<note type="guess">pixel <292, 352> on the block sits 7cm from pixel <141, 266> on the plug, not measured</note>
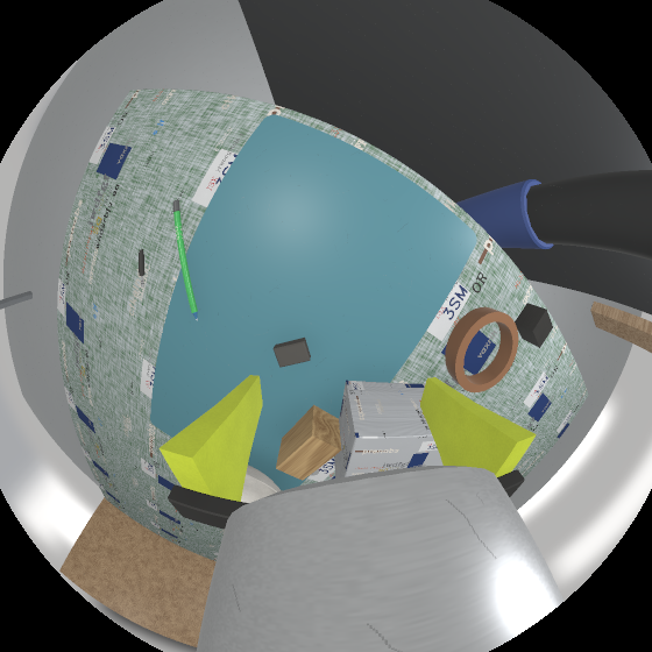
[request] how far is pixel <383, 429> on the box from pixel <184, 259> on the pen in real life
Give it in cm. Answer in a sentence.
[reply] Pixel <184, 259> on the pen and pixel <383, 429> on the box are 24.1 centimeters apart.
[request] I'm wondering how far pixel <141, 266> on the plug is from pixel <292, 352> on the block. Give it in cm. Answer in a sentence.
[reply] Between pixel <292, 352> on the block and pixel <141, 266> on the plug, the distance is 20 centimeters.
